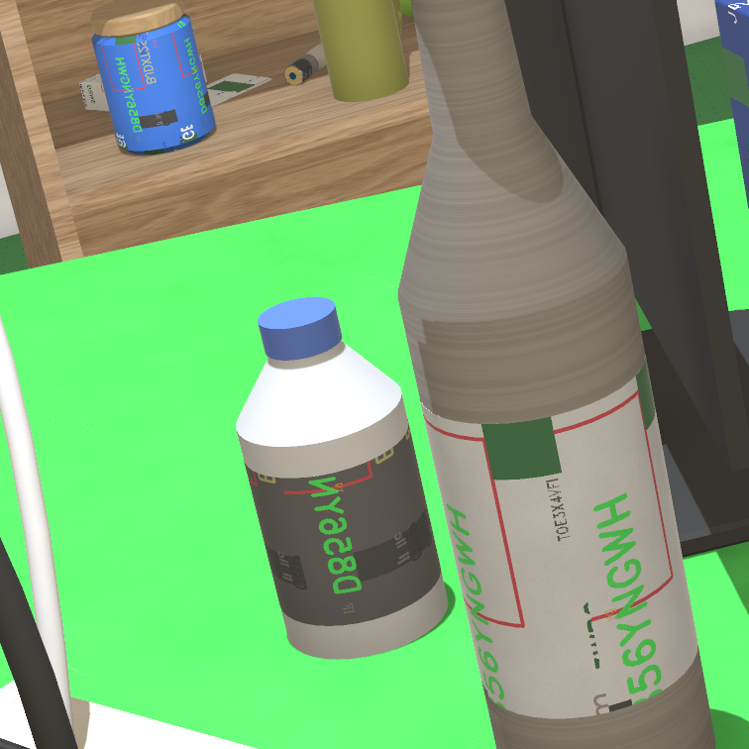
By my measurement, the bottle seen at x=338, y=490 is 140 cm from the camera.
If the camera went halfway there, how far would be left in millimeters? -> 700 mm
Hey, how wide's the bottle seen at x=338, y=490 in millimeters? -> ~86 mm
